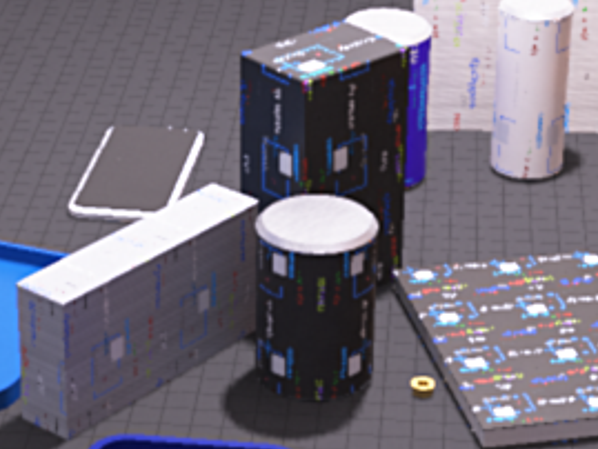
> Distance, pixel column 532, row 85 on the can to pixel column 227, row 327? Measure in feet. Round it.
~1 ft
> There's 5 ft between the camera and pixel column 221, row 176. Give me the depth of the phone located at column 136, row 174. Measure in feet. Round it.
~5 ft
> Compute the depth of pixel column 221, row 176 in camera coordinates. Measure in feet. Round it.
5 ft
